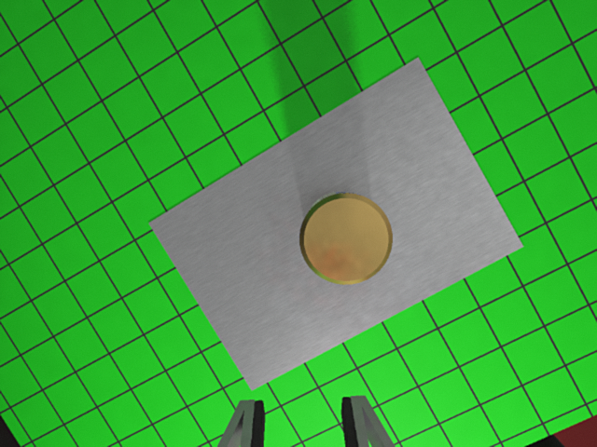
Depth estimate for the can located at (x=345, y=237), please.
Around 11 in.
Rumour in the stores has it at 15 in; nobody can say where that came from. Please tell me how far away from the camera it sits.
Around 11 in.
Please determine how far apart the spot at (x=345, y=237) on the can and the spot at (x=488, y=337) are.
Around 9 in.
